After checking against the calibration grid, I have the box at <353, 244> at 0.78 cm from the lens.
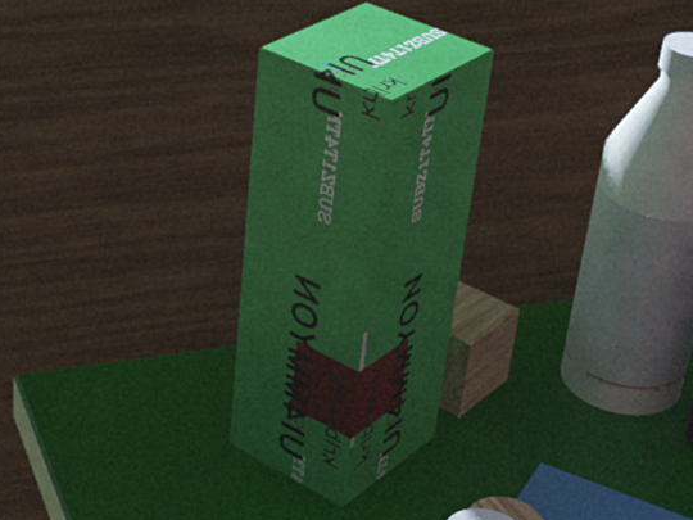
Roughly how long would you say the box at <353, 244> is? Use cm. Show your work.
0.78 cm can't be right, so I'll go by the picture.
Depth ≈ 78.4 cm
Opposite edges: (309, 488), (383, 10)
Size in the image = √((383 - 309)² + (488 - 10)²) = 484 px
Focal length ≈ 1650 px
Actual size = depth × size in the image / focal length = 78.4 × 484 / 1650 = 23.0 cm
